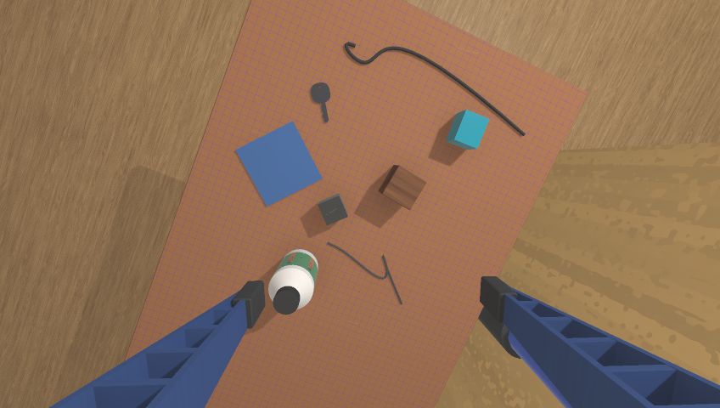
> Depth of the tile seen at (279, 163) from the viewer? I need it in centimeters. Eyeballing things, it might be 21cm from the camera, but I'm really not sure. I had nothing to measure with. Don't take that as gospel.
44
